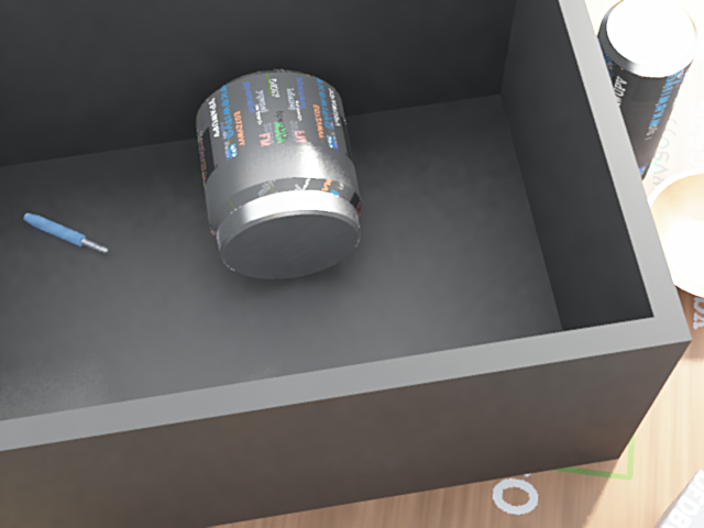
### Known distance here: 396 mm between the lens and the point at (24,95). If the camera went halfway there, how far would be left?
198 mm

